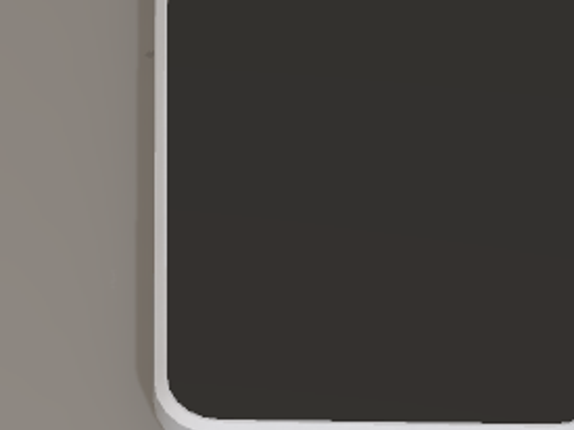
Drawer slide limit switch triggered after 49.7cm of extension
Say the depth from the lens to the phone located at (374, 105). 82.7cm
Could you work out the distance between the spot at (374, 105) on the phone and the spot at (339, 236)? 2.9cm
